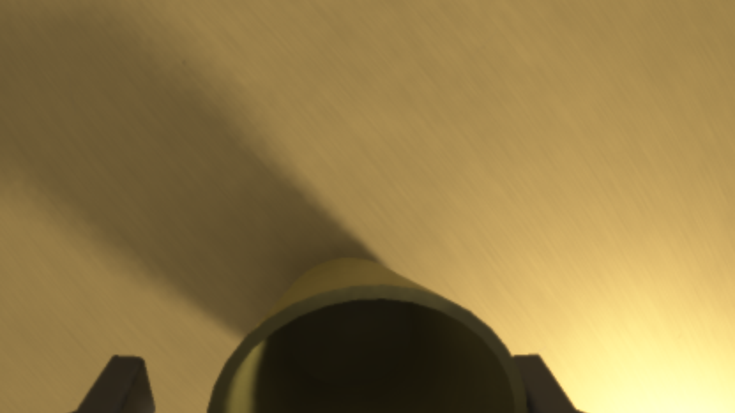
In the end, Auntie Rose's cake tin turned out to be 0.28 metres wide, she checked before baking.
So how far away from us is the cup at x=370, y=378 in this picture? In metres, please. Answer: Depth: 0.2 metres.
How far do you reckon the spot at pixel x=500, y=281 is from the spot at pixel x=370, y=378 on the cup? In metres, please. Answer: Roughly 0.06 metres.
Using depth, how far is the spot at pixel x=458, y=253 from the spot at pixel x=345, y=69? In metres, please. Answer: roughly 0.08 metres
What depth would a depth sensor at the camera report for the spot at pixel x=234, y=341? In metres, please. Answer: The depth is 0.19 metres.
